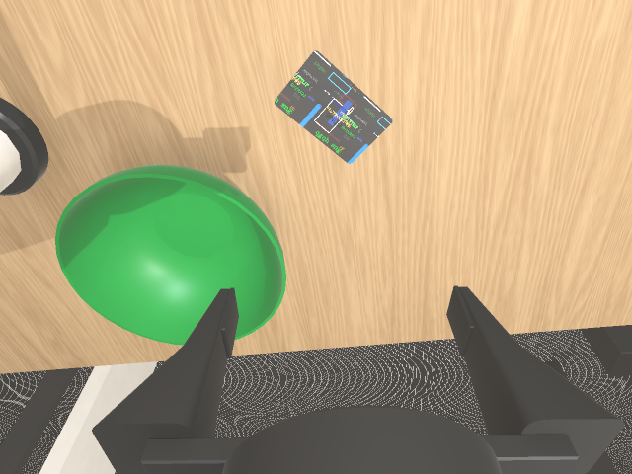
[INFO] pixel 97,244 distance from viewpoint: 39 cm.
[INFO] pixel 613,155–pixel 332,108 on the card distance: 24.9 cm.
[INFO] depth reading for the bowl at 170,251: 43.3 cm.
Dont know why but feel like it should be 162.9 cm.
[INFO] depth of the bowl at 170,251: 43.3 cm.
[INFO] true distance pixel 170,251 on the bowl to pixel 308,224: 14.7 cm.
